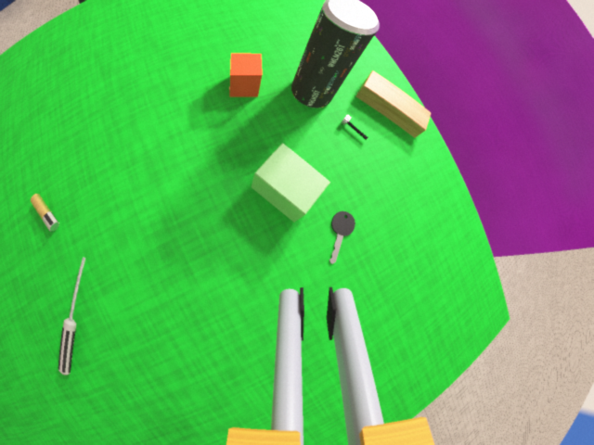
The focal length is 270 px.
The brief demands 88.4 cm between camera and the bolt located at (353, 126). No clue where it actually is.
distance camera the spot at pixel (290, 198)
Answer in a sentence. The distance from the camera to the spot at pixel (290, 198) is 23.3 cm.
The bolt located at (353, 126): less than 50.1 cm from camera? Yes.
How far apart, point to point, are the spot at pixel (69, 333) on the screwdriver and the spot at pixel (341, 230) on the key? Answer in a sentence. In the real scene, the spot at pixel (69, 333) on the screwdriver and the spot at pixel (341, 230) on the key are separated by 31.5 cm, point to point.
